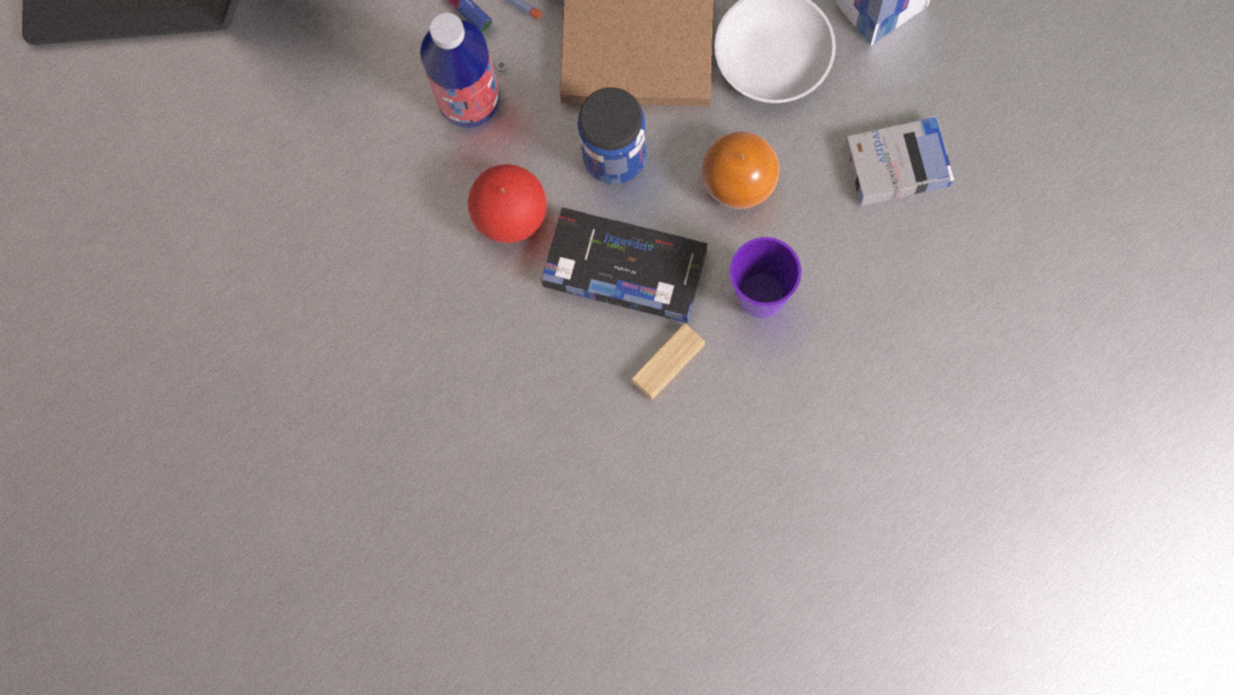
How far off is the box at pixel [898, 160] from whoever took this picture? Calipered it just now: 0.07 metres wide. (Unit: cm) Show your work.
Real size = 7.0 cm, as given
Edges: (851, 171), (946, 150)
Size in pixels = √((946 − 851)² + (171 − 150)²) = 97 px
Focal length ≈ 1790 px
Depth = focal length × real size / size in pixels = 1790 × 7.0 / 97 = 129.2 cm
